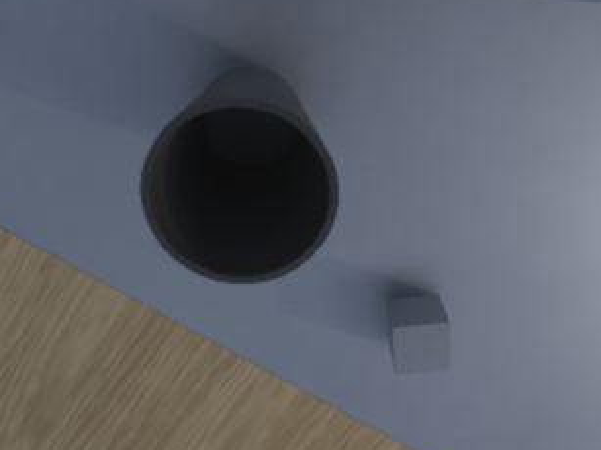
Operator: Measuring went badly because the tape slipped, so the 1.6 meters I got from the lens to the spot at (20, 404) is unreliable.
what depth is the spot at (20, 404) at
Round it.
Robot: About 1.26 meters.
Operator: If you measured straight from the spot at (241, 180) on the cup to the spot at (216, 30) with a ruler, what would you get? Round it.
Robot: About 0.06 meters.
